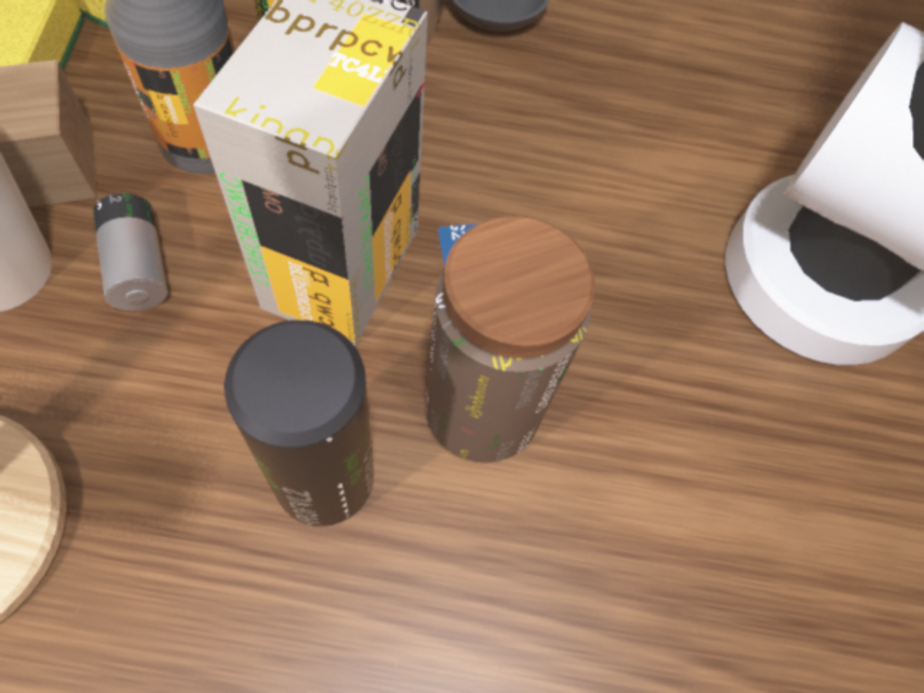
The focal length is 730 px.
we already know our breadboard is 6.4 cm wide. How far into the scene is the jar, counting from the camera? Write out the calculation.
Actual size ≈ 6.0 cm
Opposite edges: (433, 311), (567, 365)
Size in pixels = √((567 − 433)² + (365 − 311)²) = 144 px
Distance from the camera = focal length × actual size / size in pixels = 730 × 6.0 / 144 = 30.4 cm
